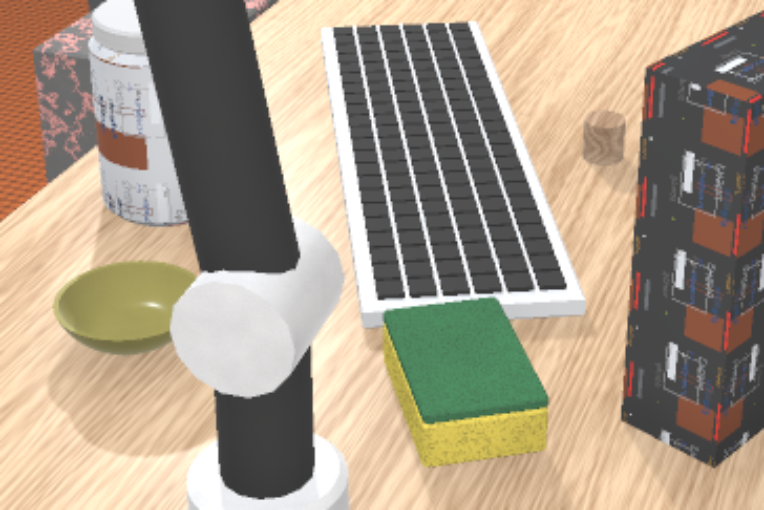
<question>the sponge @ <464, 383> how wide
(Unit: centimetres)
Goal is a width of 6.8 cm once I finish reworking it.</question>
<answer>7.3 cm.</answer>
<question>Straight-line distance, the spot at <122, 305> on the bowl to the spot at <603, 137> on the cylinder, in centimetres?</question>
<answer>35.6 cm.</answer>
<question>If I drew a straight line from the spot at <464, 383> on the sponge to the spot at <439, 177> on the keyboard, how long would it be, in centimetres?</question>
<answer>25.9 cm.</answer>
